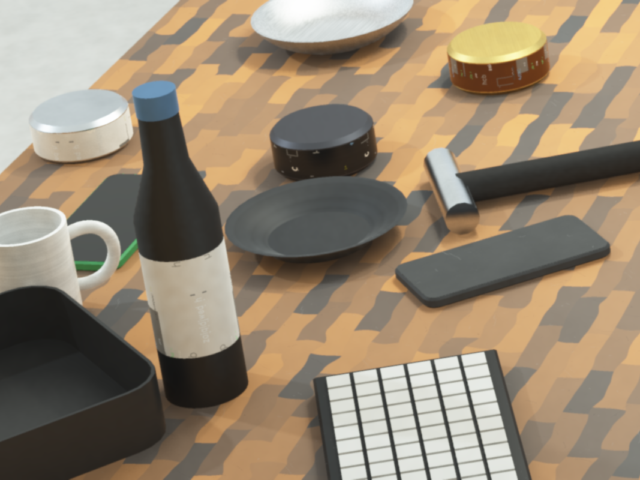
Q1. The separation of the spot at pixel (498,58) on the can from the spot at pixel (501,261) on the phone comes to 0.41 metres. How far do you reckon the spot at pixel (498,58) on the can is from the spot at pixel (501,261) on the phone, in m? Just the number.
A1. 0.41

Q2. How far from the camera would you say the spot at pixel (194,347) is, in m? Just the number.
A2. 2.65

